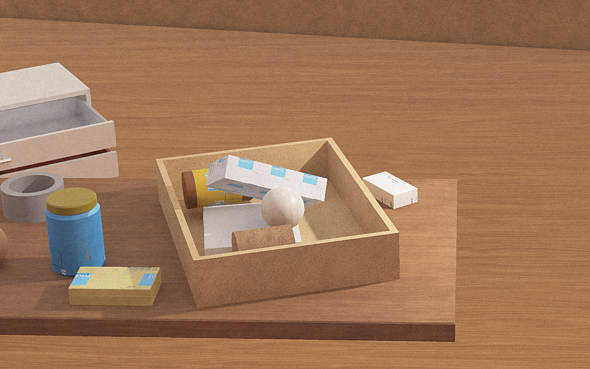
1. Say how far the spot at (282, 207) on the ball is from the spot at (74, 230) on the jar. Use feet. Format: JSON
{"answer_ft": 1}
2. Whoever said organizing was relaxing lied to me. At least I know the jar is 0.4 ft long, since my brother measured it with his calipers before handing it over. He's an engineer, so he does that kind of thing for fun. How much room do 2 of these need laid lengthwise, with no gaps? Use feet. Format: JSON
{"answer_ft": 0.8}
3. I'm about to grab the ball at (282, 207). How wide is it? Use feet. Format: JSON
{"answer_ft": 0.2}
